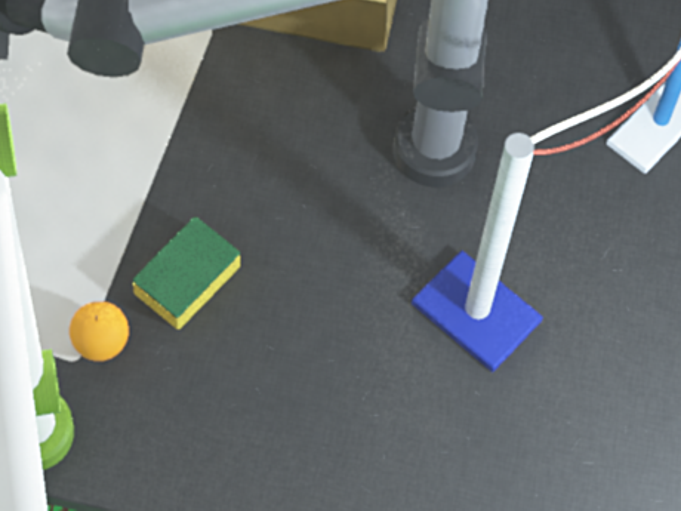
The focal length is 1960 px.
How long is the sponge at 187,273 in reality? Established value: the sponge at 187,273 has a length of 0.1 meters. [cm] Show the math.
True size ≈ 10.0 cm (as stated)
Answer: 10.0 cm
